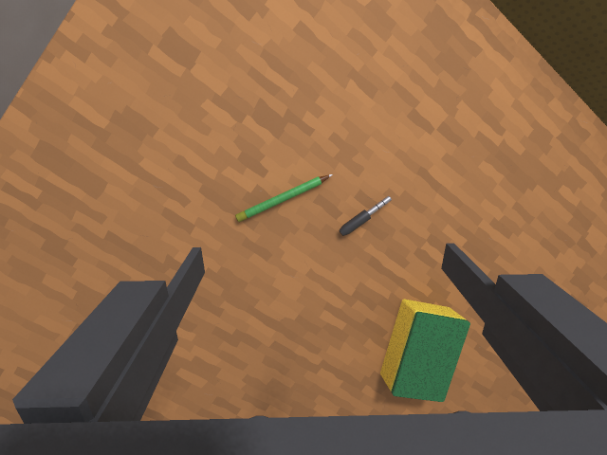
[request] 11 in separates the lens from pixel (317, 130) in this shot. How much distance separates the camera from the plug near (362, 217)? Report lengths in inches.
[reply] 11 in
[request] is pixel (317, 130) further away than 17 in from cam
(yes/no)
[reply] no
